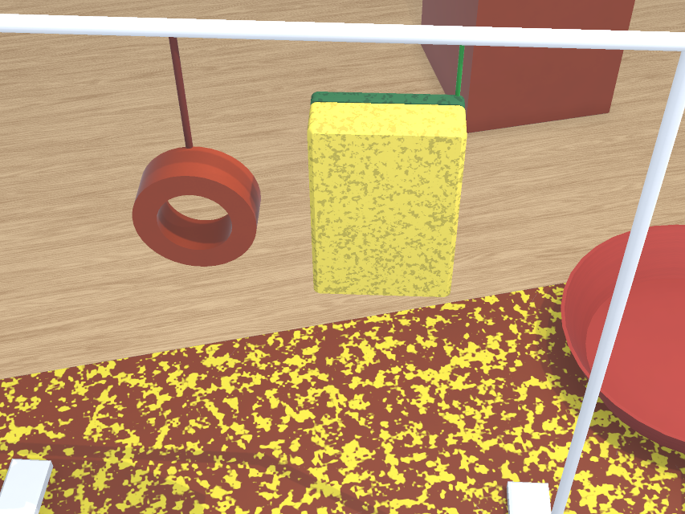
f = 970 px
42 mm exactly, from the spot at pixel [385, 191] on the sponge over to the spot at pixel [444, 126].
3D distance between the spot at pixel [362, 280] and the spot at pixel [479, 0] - 2043 mm
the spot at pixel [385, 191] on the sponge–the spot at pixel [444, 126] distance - 42 mm
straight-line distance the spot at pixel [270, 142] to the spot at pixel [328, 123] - 2273 mm
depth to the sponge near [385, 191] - 433 mm
